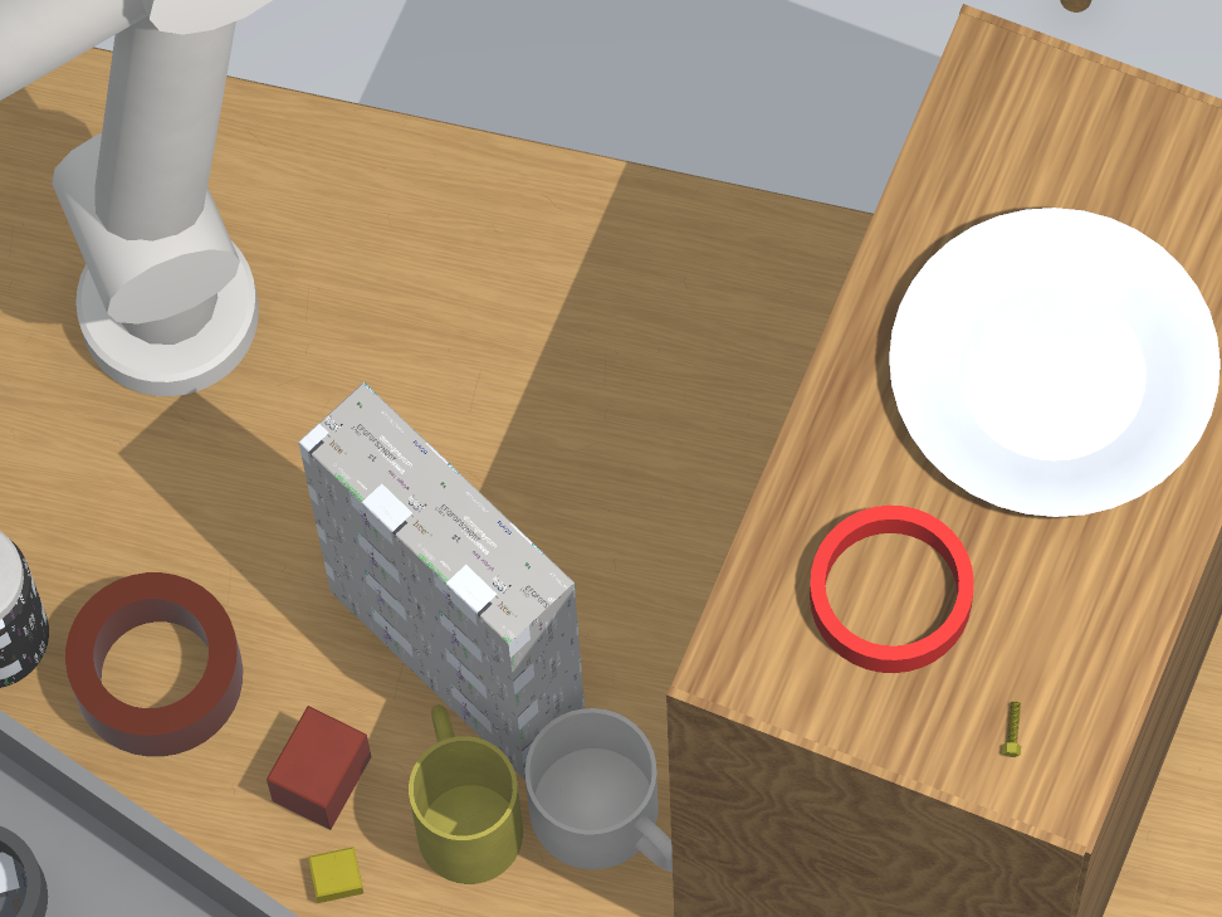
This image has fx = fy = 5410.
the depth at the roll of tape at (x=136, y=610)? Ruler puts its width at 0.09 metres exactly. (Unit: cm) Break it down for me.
Real span = 9.0 cm (given)
Edge pixels: (72, 691), (236, 637)
Apparent span = sqrt((236 - 72)**2 + (691 - 637)**2) = 173 px
Depth = focal length * real span / apparent span = 5410 * 9.0 / 173 = 281.4 cm
